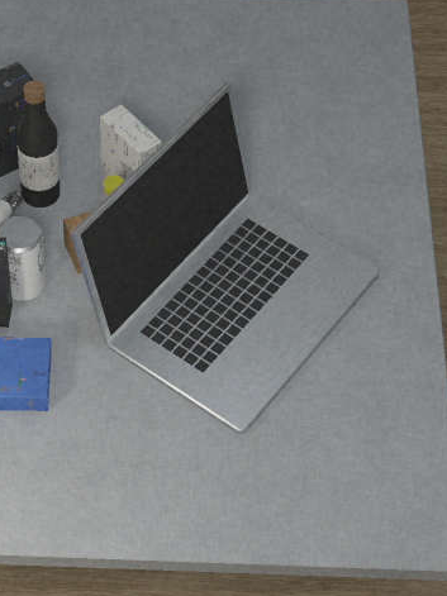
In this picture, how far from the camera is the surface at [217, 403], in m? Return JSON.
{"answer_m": 2.2}
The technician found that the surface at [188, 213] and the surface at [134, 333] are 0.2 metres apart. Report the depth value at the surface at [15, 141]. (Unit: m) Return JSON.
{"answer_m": 2.5}
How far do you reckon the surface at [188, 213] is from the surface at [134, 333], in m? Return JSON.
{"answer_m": 0.2}
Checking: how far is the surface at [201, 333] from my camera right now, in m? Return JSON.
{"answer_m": 2.3}
